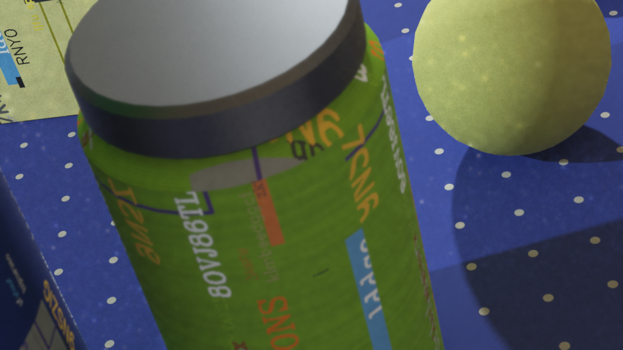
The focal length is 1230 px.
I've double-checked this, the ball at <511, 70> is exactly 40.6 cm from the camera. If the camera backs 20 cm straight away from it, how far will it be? 60.6 cm
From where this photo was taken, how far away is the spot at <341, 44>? approx. 27.9 cm
